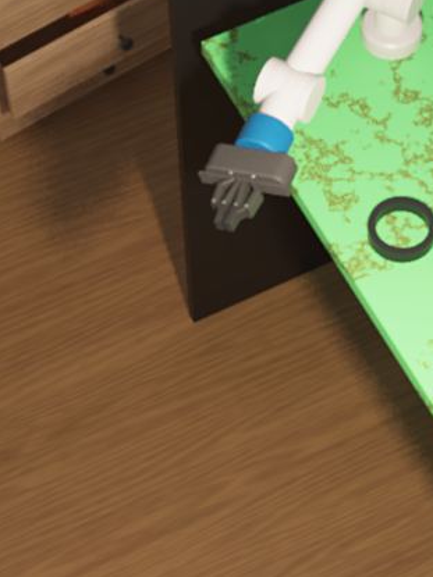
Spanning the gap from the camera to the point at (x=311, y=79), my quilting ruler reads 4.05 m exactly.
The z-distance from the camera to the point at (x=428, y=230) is 4.22 m.
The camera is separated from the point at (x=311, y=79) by 4.05 m.
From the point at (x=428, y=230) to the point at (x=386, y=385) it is 1.24 m.
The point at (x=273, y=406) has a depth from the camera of 5.39 m.
